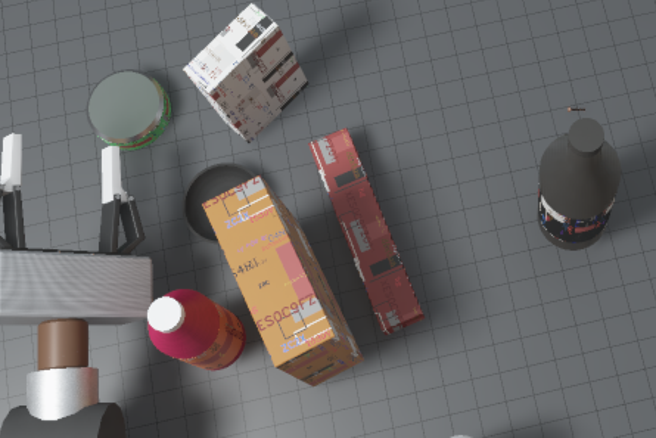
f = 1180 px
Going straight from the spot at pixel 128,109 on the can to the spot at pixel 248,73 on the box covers 189mm.
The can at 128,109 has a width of 84mm.
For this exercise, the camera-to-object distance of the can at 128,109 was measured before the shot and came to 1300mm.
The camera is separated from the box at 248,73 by 1194mm.
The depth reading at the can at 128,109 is 1300mm.
